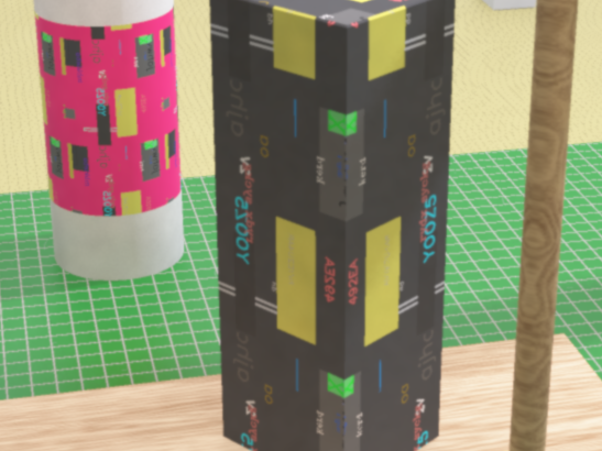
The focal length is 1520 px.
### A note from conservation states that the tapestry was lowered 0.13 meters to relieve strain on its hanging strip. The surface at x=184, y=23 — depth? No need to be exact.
About 3.52 meters.

